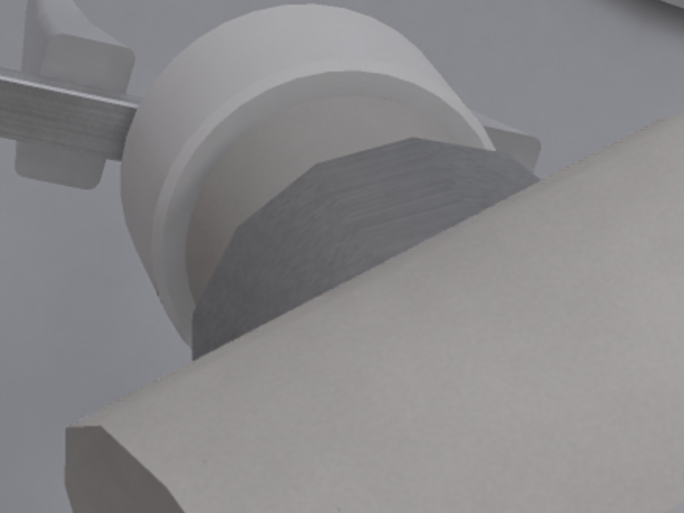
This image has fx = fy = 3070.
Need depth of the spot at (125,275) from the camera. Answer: 719 millimeters
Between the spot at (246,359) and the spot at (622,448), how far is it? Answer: 51 millimeters
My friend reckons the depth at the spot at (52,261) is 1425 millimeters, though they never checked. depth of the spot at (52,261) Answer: 723 millimeters
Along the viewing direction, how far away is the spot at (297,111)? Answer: 506 millimeters
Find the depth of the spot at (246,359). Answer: 396 millimeters
